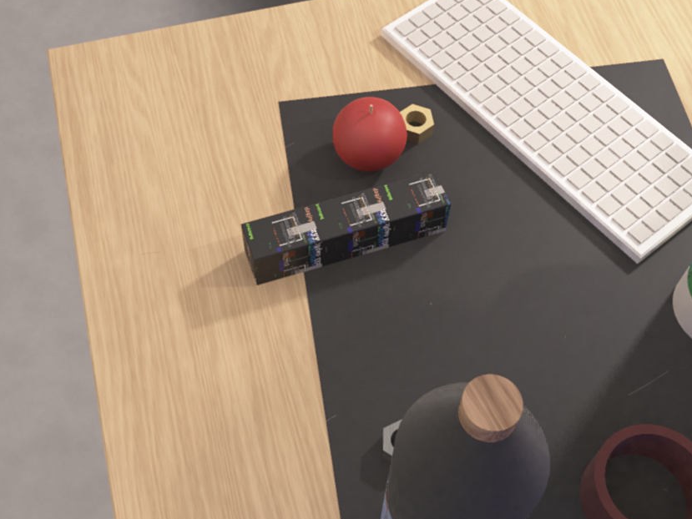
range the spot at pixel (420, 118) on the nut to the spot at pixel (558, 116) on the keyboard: 13 cm
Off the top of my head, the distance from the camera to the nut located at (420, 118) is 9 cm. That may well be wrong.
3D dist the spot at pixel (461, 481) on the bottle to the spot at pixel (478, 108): 52 cm
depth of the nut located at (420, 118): 95 cm
